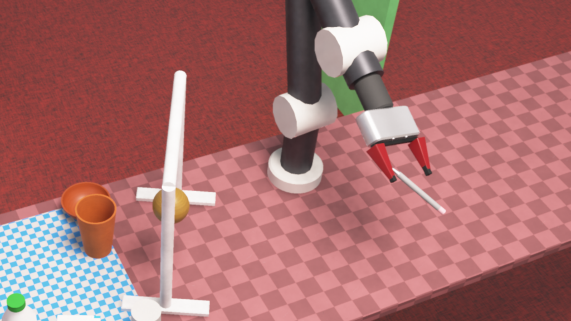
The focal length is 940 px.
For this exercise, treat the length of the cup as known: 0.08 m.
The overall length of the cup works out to 0.08 m.
